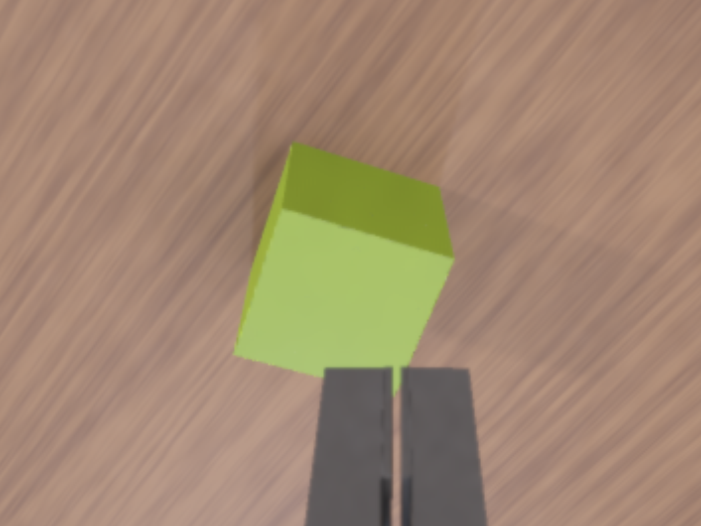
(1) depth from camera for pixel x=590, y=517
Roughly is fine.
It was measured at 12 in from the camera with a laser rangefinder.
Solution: 12 in
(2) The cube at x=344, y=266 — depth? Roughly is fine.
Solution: 8 in
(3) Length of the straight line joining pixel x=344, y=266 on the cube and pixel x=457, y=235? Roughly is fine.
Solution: 2 in
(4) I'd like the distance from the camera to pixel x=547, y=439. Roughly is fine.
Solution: 11 in
